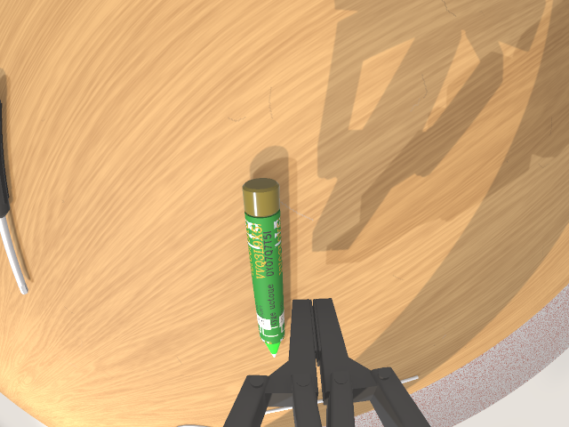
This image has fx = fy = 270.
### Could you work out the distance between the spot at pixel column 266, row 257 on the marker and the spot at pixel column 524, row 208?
16.4 cm

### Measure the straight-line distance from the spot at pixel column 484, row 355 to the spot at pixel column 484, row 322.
216 cm

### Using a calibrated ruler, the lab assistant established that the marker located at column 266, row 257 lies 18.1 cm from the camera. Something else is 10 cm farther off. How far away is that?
28.1 cm

